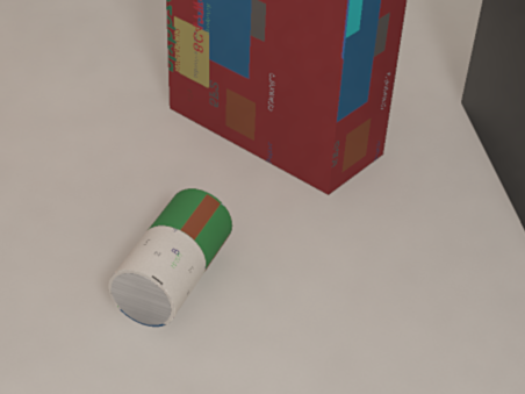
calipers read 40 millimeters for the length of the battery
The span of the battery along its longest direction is 40 millimeters.
